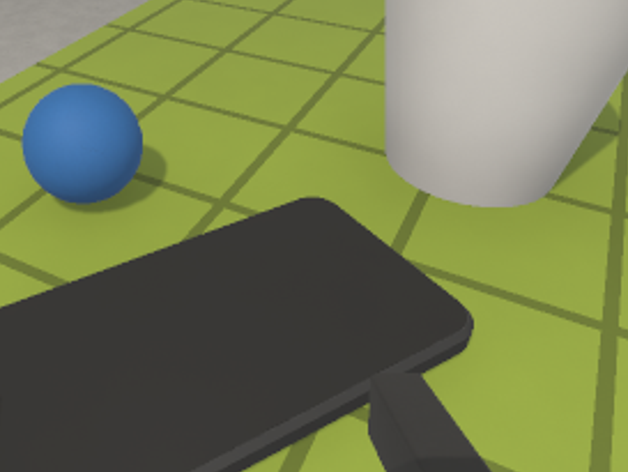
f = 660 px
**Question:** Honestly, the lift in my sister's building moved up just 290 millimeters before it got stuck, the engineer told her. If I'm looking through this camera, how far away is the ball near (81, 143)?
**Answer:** About 188 millimeters.

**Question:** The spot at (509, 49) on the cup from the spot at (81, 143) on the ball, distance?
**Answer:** About 125 millimeters.

